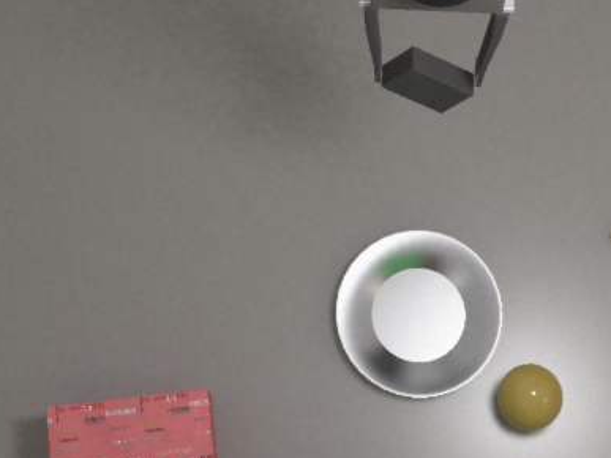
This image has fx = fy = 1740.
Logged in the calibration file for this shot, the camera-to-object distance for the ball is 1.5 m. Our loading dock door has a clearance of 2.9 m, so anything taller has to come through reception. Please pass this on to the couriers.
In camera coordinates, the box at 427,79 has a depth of 1.3 m.
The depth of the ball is 1.5 m.
